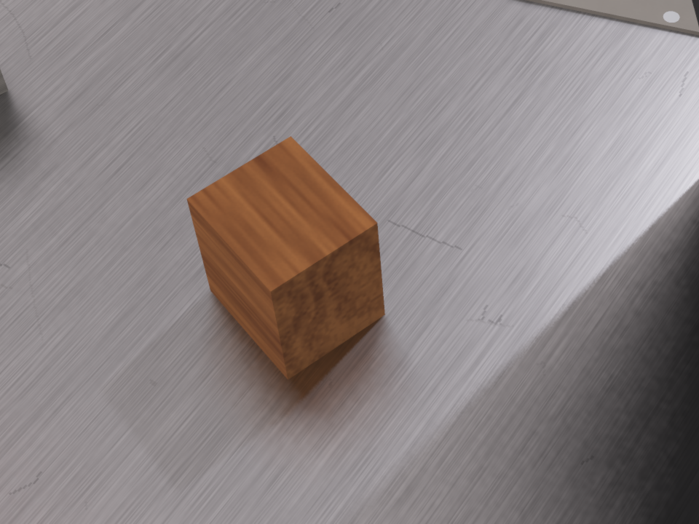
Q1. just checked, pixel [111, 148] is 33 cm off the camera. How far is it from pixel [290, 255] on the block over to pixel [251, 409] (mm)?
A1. It comes to 37 mm.

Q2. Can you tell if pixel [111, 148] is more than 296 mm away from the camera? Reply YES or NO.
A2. YES

